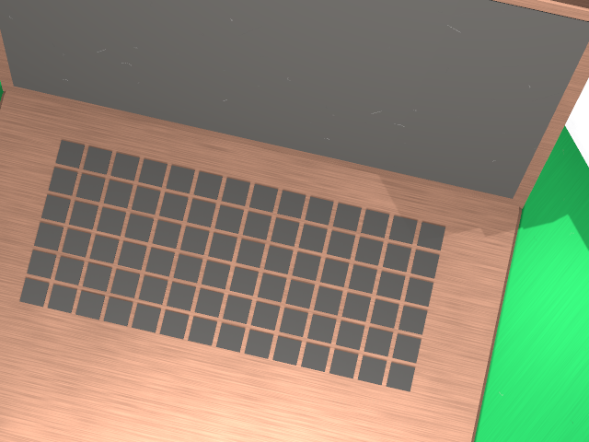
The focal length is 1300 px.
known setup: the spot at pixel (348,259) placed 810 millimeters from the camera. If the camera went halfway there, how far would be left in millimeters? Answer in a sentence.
That would be 405 millimeters.
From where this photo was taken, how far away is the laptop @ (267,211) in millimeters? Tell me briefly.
814 millimeters.
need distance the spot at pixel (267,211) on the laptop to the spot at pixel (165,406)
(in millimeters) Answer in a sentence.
I get 136 millimeters.
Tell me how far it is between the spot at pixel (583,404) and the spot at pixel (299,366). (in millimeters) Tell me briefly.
Straight line: 178 millimeters.
